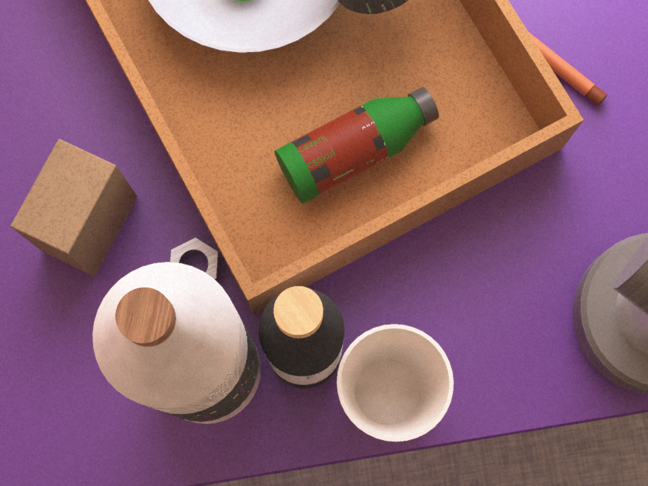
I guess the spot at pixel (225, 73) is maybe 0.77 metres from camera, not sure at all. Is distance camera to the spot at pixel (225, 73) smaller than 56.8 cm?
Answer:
No
